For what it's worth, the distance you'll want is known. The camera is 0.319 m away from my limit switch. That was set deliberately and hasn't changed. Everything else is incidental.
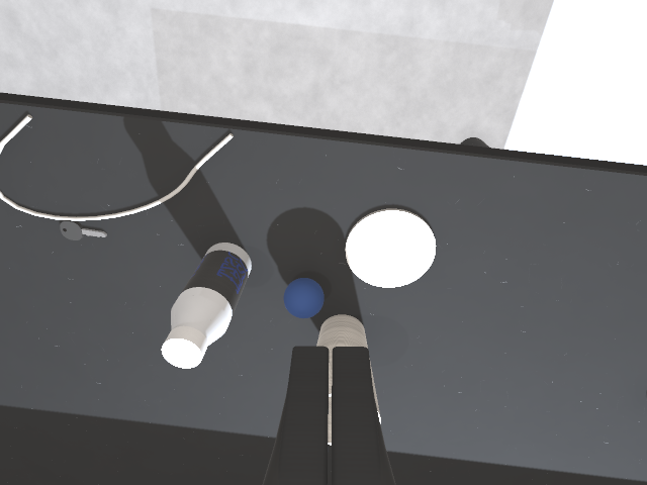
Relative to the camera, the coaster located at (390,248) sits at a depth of 0.371 m.
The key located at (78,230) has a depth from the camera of 0.384 m.
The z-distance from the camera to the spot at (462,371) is 0.449 m.
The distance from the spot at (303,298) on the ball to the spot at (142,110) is 0.221 m.
